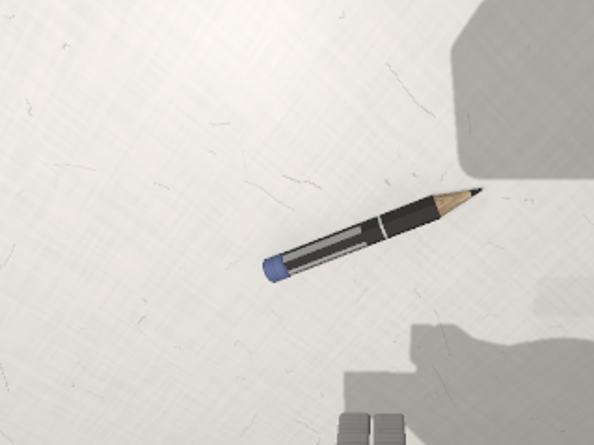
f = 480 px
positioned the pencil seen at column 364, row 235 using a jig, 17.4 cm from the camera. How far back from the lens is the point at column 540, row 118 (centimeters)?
about 16.1 cm
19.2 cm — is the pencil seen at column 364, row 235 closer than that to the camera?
yes
